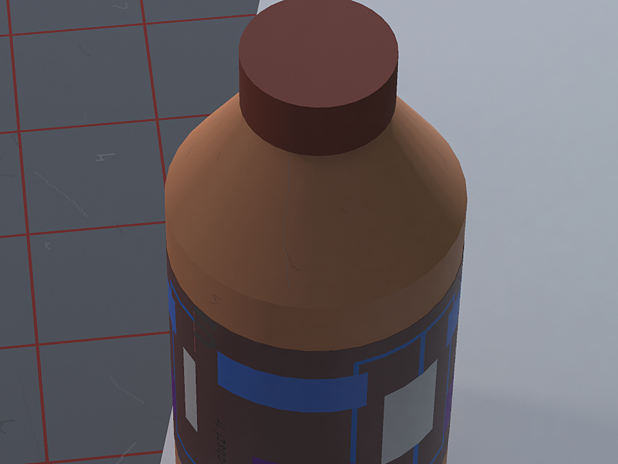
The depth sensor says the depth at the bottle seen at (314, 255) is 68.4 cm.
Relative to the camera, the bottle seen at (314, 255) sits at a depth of 68.4 cm.
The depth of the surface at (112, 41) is 91.8 cm.
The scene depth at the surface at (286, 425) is 72.4 cm.
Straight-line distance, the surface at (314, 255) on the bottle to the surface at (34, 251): 19.3 cm.
